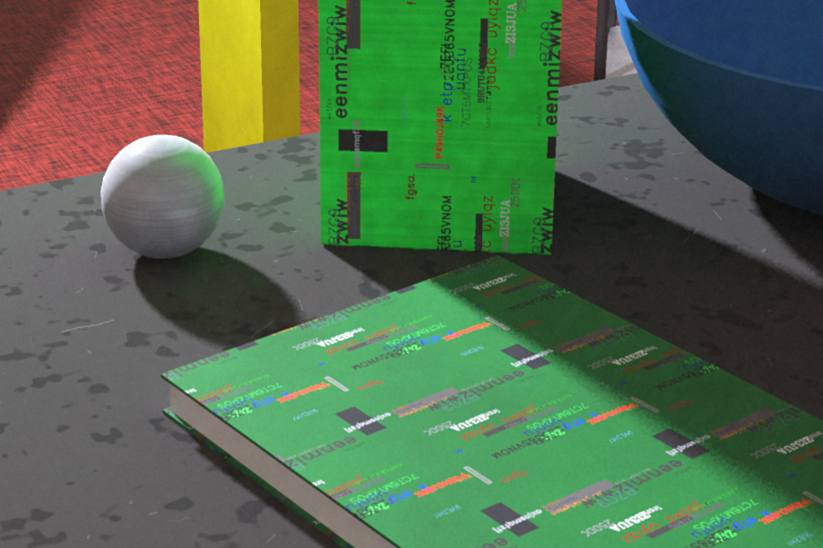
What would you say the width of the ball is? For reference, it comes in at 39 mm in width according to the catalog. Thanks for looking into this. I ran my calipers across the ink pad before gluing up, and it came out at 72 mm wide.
39 mm.
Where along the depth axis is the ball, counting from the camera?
612 mm.
